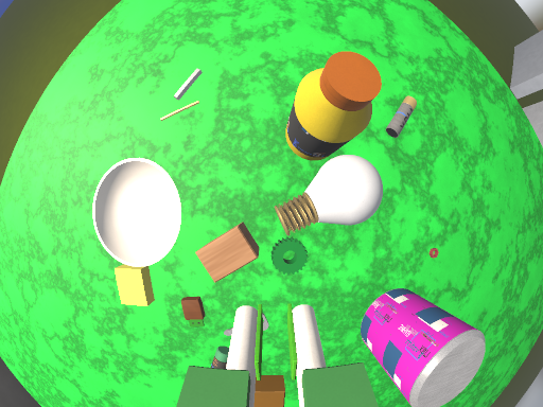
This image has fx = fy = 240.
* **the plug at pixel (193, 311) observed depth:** 7.6 inches.
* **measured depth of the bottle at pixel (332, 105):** 4.5 inches.
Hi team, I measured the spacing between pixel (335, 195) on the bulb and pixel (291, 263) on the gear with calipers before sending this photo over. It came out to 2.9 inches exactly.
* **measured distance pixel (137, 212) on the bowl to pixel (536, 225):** 23.8 inches.
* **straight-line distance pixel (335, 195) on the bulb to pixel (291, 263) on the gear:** 2.9 inches.
